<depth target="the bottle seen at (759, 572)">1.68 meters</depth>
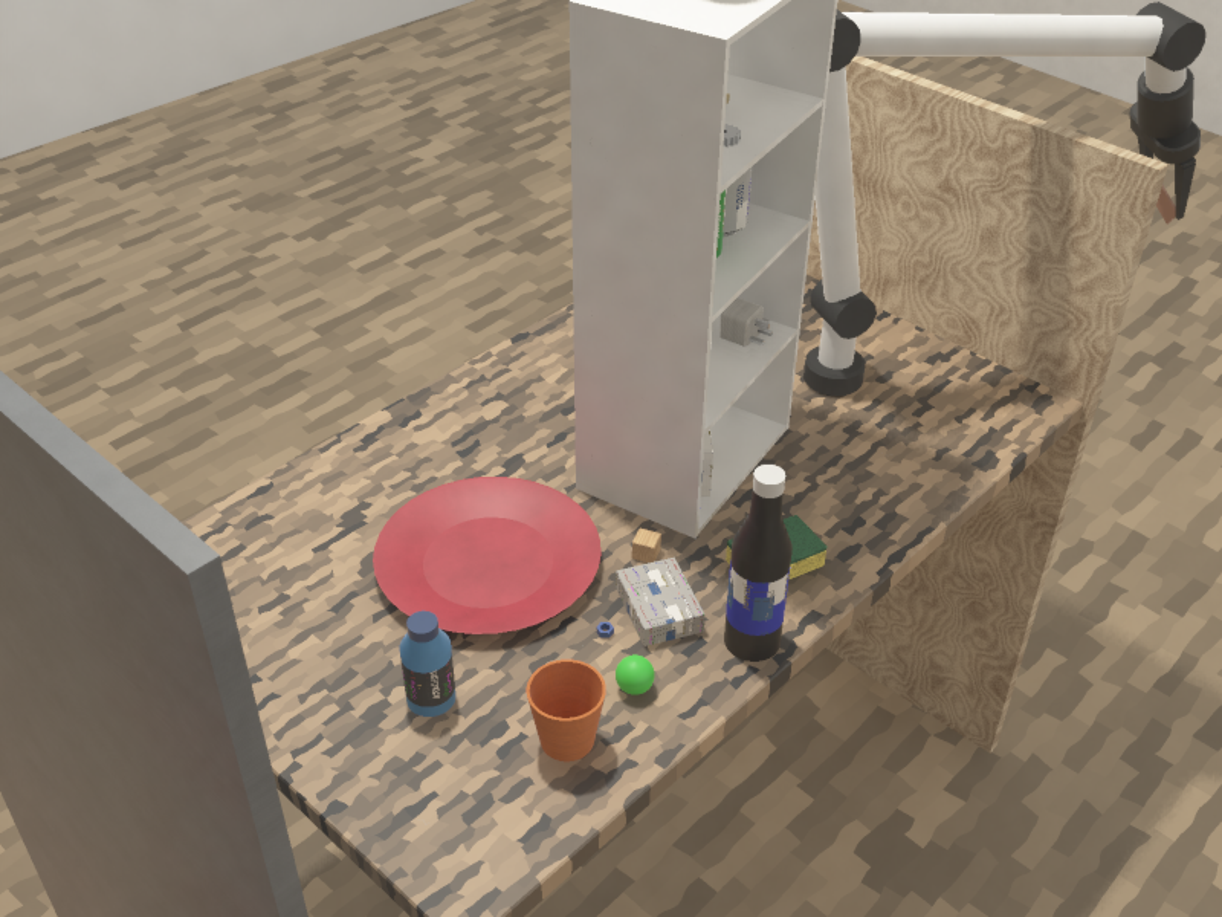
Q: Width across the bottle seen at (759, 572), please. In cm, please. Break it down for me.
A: Distance from the camera = 168.0 cm (as stated)
Opposite edges: (730, 560), (788, 565)
Apparent span = √((788 − 730)² + (565 − 560)²) = 58 px
Focal length ≈ 1360 px
Actual span = distance from the camera × apparent span / focal length = 168.0 × 58 / 1360 = 7.2 cm
